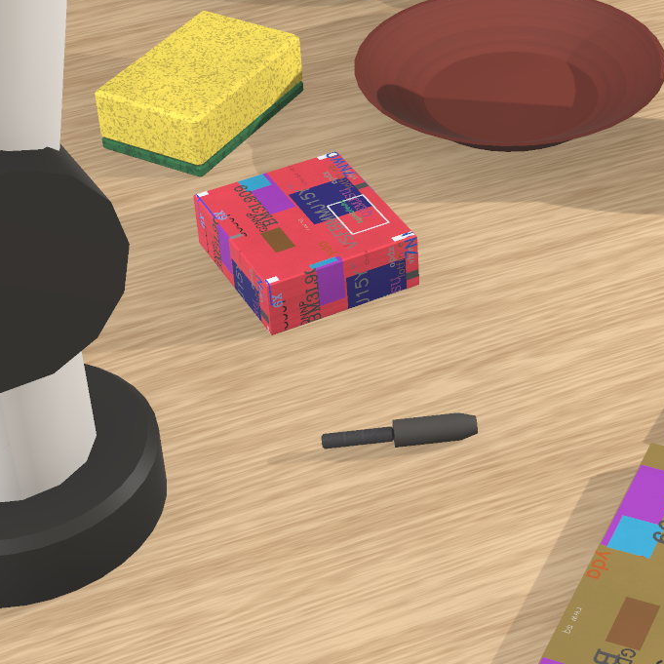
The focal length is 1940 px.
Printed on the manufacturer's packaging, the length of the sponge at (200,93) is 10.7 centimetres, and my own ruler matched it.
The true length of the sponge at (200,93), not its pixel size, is 10.7 centimetres.
